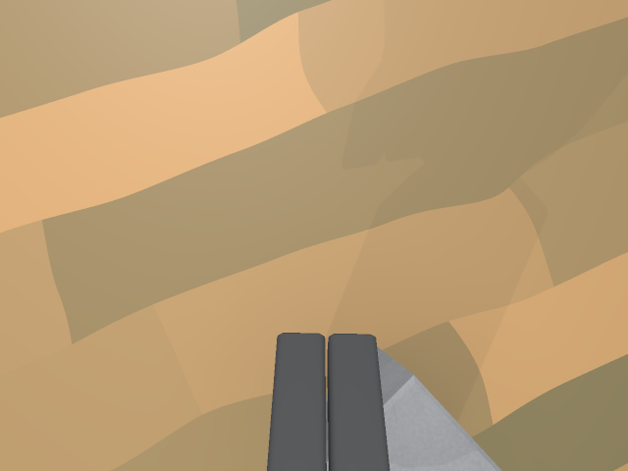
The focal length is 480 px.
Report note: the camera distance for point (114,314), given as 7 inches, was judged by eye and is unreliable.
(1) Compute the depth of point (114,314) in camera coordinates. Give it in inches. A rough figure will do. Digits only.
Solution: 5
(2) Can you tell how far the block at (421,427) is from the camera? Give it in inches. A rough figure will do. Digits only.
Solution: 4
